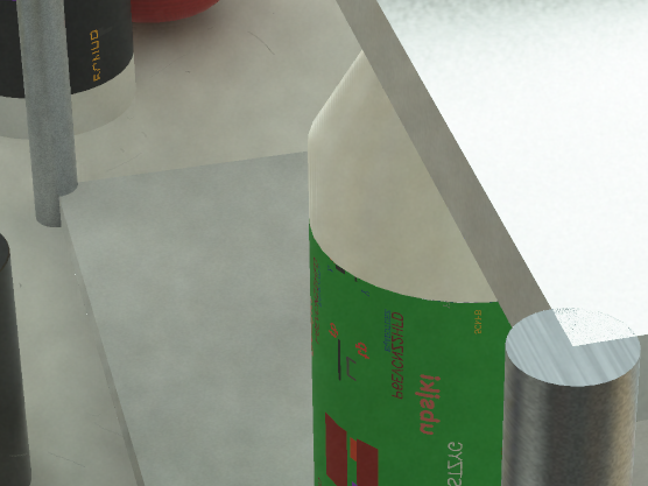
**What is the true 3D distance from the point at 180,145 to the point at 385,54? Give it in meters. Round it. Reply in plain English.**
They're about 0.49 m apart.

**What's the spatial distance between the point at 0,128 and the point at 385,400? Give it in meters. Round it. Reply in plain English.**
approx 0.3 m

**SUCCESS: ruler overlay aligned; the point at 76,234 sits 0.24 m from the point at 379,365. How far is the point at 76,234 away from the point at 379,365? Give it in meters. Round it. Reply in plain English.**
0.24 m, as you mentioned.

